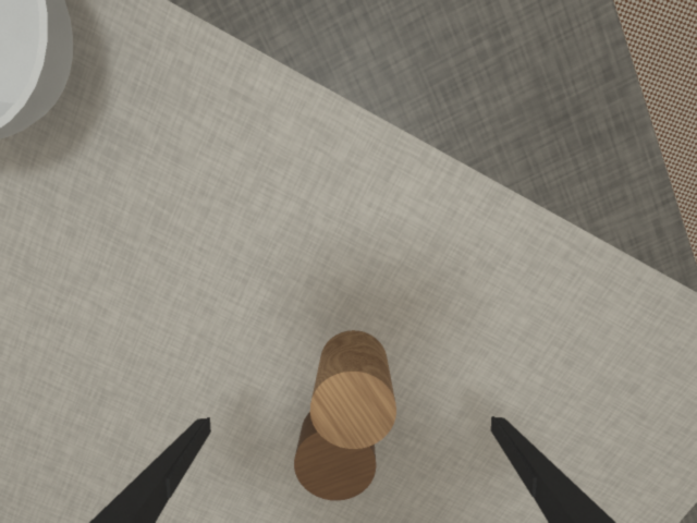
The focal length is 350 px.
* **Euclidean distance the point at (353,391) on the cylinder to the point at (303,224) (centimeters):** 8.4
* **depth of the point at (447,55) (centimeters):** 16.4
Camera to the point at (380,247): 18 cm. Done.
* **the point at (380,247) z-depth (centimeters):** 18
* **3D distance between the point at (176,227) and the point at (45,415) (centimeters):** 14
